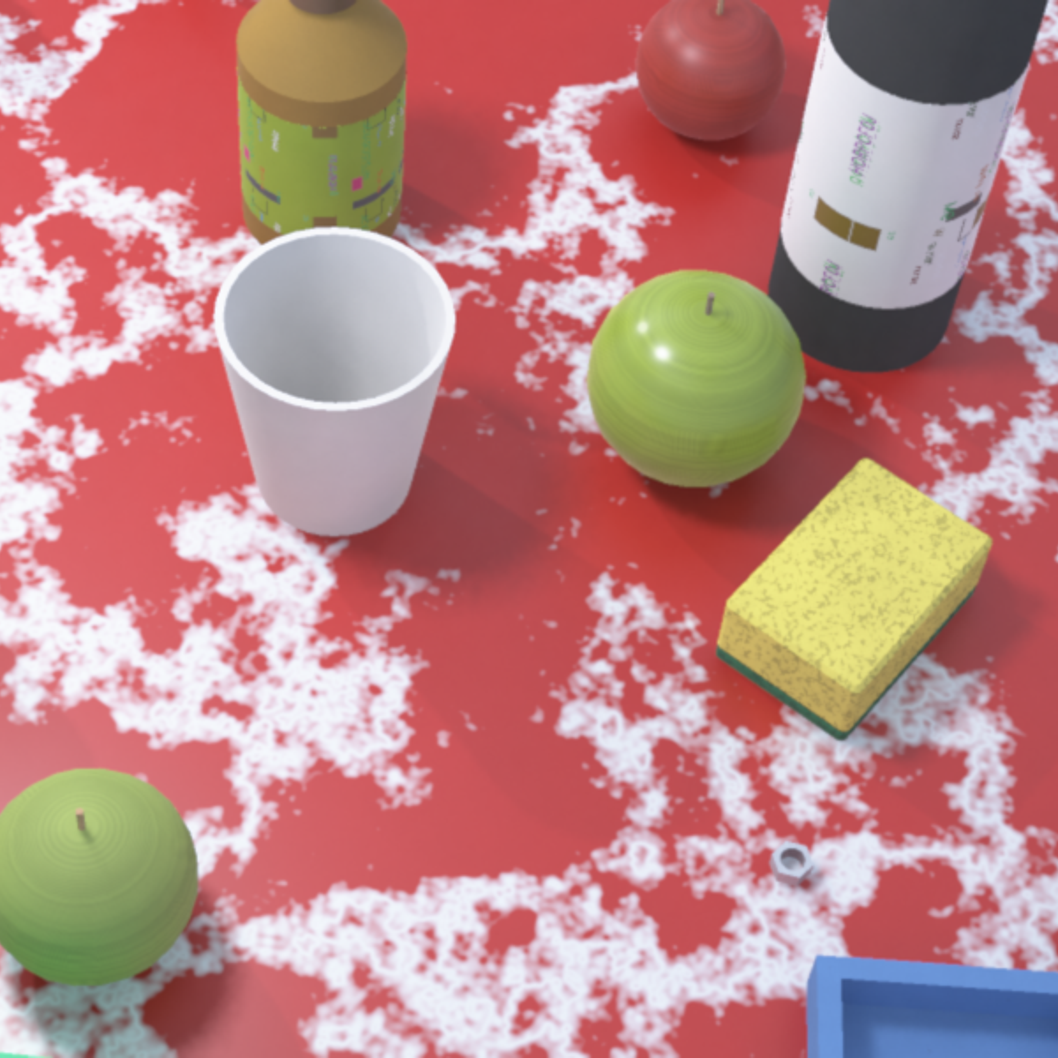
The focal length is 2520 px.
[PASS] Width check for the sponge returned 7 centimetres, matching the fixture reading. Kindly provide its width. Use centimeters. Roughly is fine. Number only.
7

